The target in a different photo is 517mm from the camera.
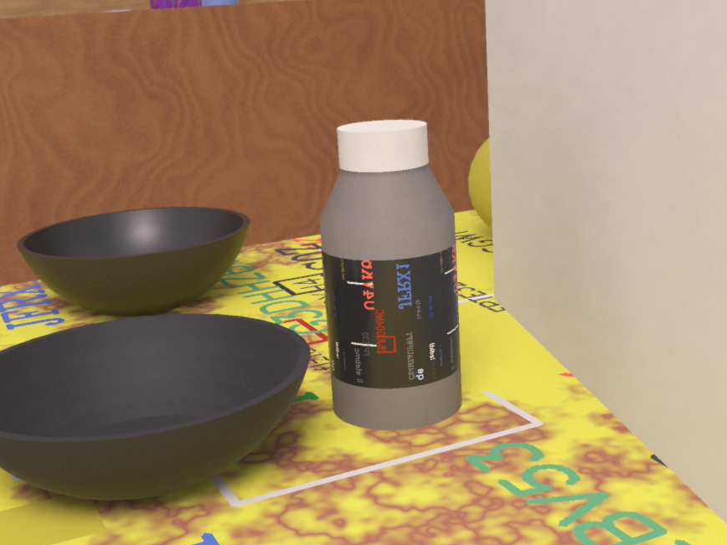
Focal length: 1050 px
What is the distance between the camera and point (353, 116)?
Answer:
889mm
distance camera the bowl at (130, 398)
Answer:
373mm
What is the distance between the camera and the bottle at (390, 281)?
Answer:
340mm
